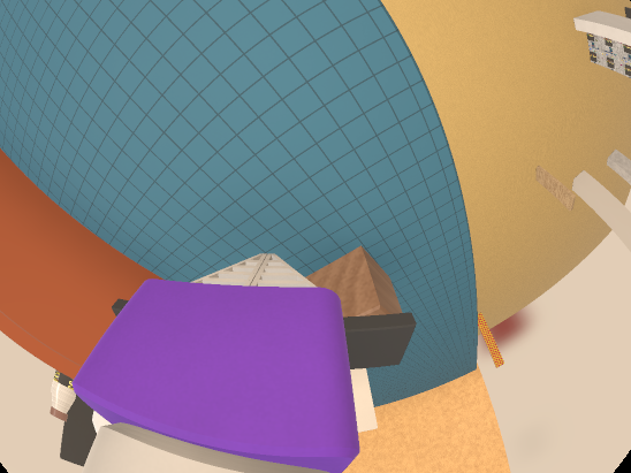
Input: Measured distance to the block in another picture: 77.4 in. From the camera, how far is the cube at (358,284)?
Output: About 4.6 in.
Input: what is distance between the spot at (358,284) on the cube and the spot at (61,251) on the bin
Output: I'd say 6.5 in.
